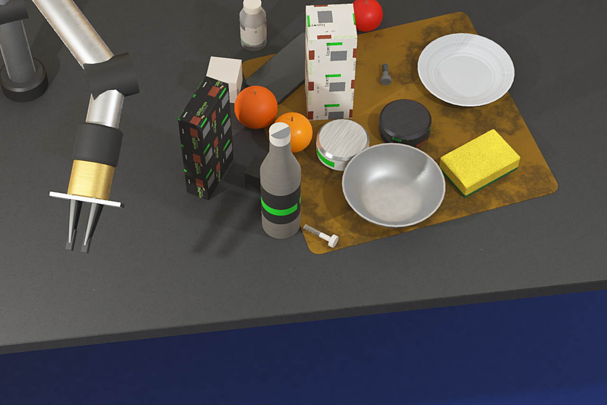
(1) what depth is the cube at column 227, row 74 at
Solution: 1.99 m
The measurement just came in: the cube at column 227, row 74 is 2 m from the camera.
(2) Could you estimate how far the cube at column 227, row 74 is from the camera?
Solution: 2 m
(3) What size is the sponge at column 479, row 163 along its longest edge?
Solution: 0.11 m
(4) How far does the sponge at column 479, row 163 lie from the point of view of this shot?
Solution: 1.92 m
